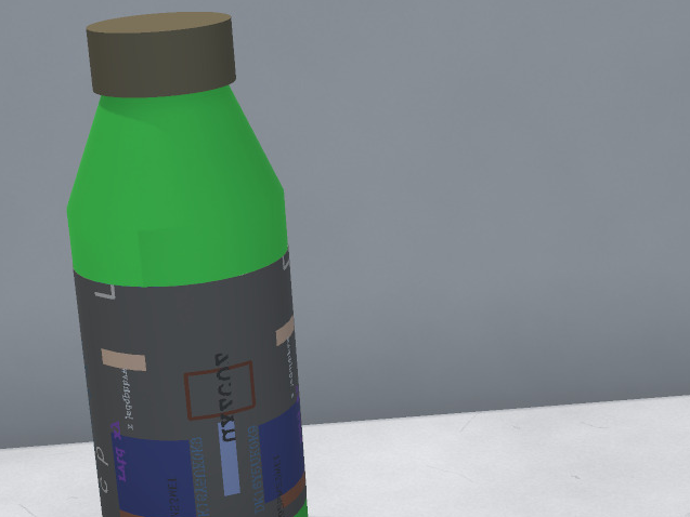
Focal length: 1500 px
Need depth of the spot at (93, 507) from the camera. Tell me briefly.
The range from the camera to the spot at (93, 507) is 376mm.

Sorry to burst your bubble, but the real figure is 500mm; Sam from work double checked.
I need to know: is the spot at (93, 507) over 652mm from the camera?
no

